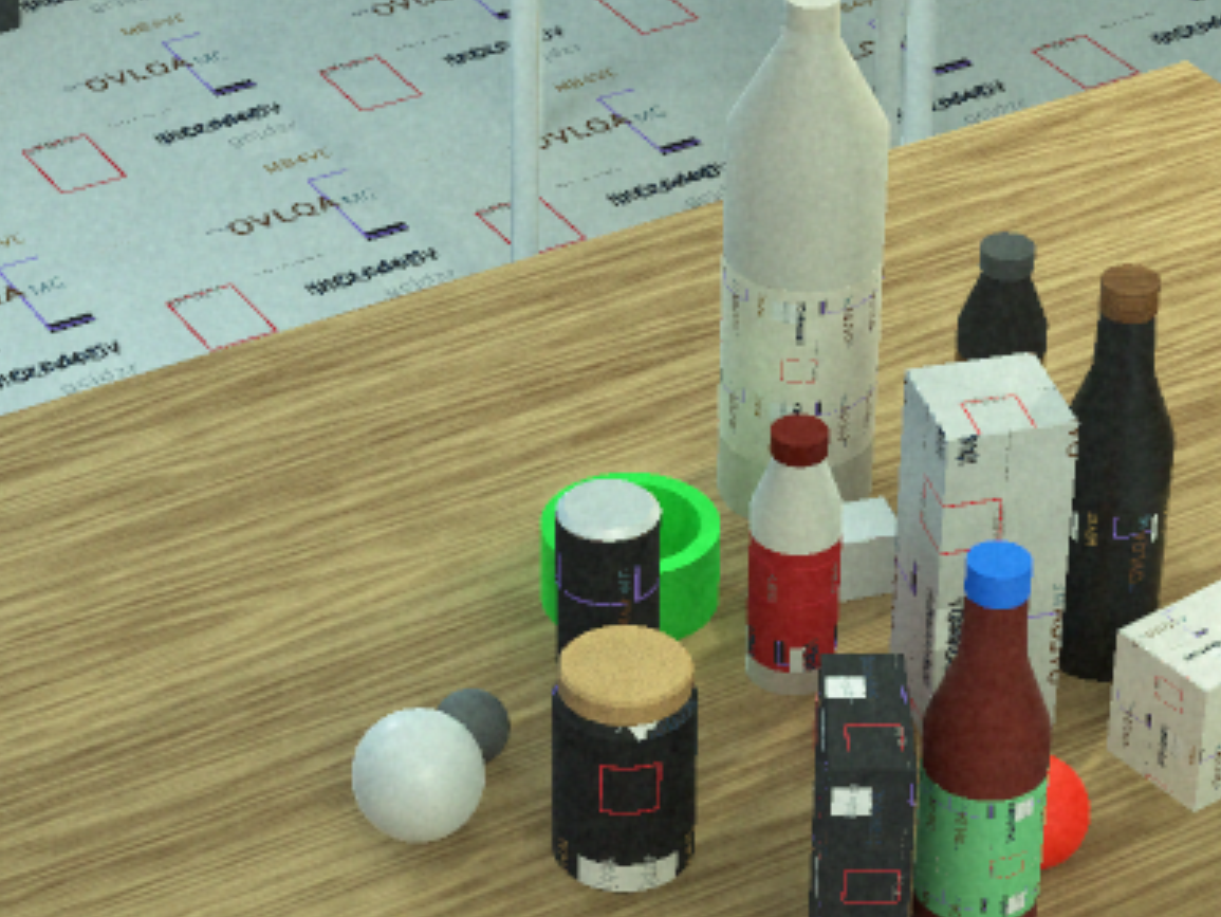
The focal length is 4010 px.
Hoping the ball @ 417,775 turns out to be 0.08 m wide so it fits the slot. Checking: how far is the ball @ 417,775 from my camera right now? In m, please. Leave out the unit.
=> 1.97
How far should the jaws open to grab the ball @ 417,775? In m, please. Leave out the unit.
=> 0.06
